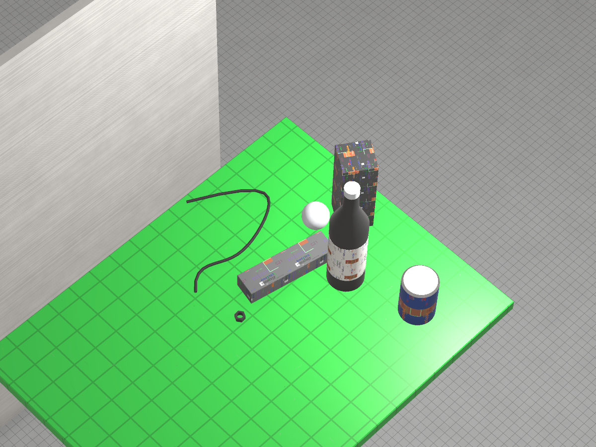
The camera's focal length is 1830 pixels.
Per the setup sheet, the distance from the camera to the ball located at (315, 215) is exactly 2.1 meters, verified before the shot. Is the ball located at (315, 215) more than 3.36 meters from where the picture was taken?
No

